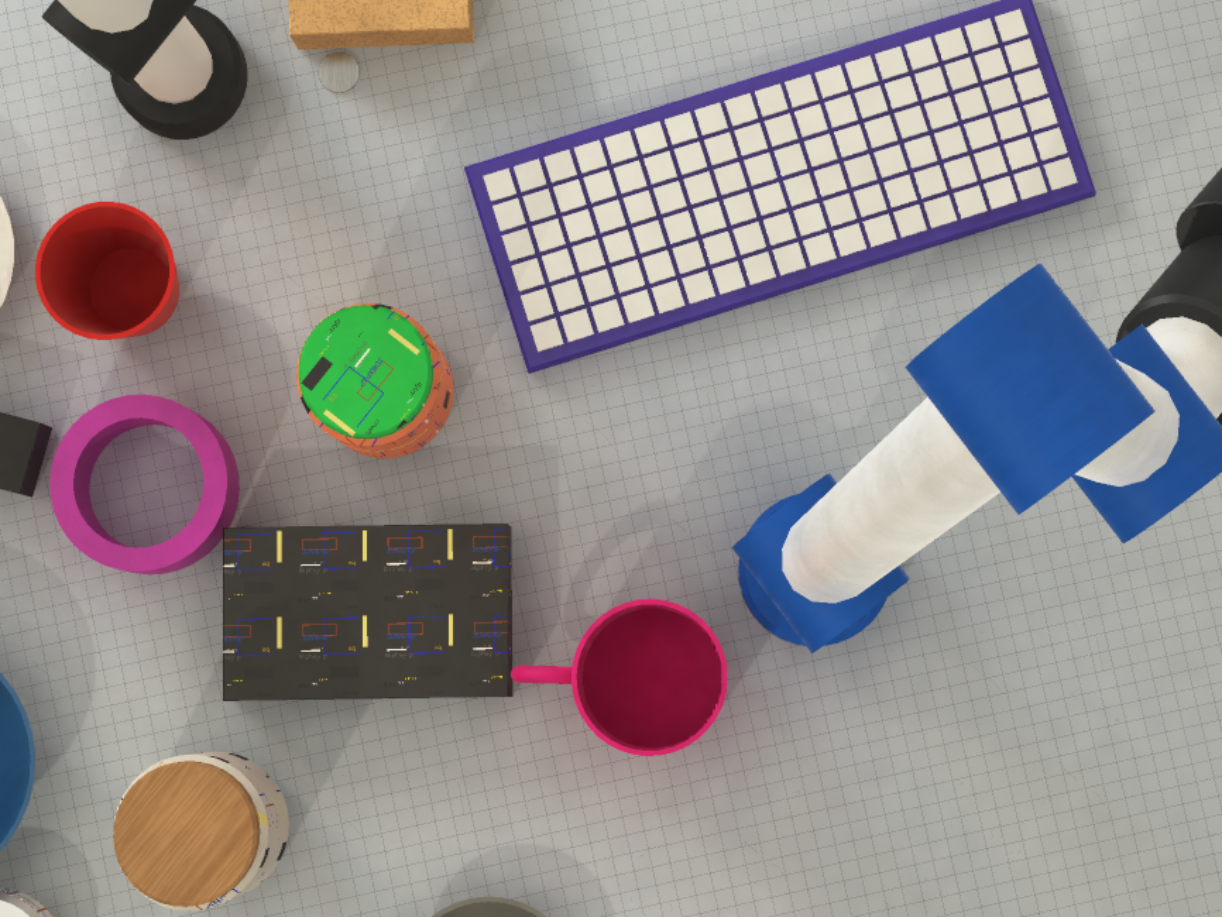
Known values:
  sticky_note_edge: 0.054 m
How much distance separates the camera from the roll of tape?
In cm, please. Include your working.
True size ~ 10.9 cm
Endpoints: (59, 443), (227, 527)
Size in the image = sqrt((227 - 59)**2 + (527 - 443)**2) = 188 px
Focal length ~ 3090 px
Distance = focal length * true size / size in the image = 3090 * 10.9 / 188 = 179.2 cm
